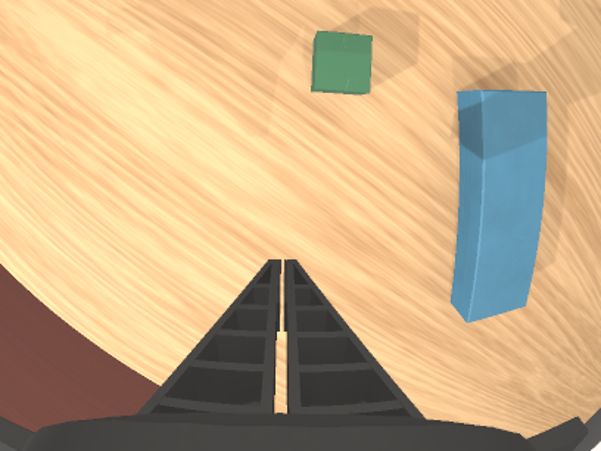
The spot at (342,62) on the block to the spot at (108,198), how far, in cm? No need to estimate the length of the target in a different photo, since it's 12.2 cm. roughly 15.7 cm
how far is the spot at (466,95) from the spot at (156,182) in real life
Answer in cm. roughly 18.3 cm
